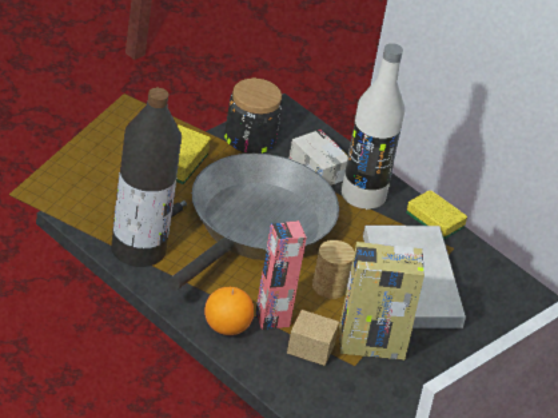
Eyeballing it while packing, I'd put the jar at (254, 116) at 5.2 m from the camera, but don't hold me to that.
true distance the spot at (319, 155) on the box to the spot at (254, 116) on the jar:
0.13 m
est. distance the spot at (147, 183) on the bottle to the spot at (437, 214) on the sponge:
0.54 m
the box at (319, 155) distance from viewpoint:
3.87 m
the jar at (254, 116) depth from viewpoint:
3.87 m
